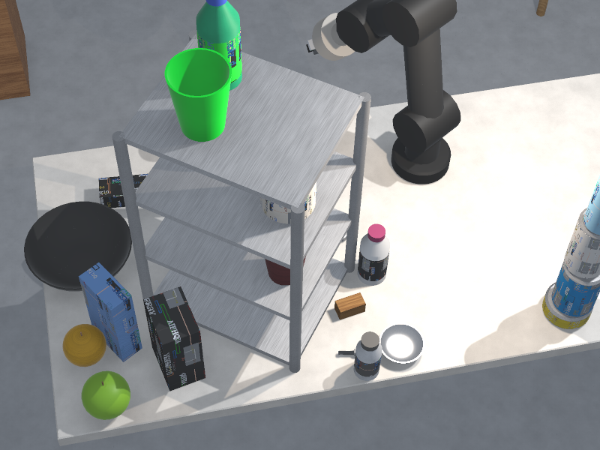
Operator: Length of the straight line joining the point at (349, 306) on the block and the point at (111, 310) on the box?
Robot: 0.43 m
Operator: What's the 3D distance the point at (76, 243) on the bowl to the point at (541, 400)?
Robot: 1.34 m
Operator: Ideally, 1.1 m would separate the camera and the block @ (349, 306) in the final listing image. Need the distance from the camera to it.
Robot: 1.98 m
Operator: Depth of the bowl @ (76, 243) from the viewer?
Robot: 2.08 m
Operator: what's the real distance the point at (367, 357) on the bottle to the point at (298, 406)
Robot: 1.01 m
